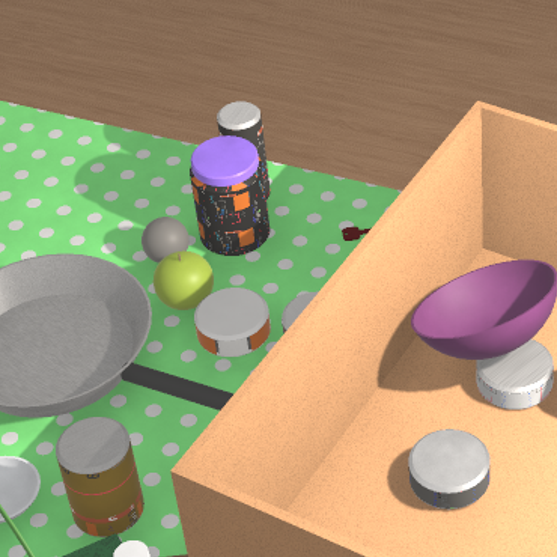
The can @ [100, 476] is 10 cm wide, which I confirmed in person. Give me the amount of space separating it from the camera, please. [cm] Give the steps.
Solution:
Real size = 10.0 cm (your figure)
Edge pixels: (65, 485), (135, 467)
Size in the image = √((135 − 65)² + (485 − 467)²) = 72 px
Focal length ≈ 1690 px
Distance from the camera = focal length × real size ÷ size in the image = 1690 × 10.0 ÷ 72 = 234.7 cm
